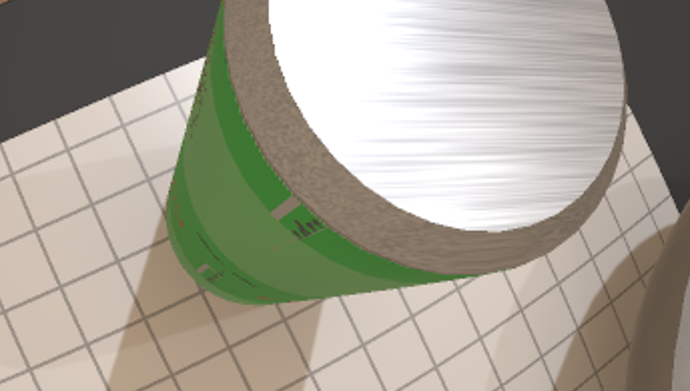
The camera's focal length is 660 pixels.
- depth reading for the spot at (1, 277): 0.169 m
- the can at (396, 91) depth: 0.066 m
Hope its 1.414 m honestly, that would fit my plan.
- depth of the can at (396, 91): 0.066 m
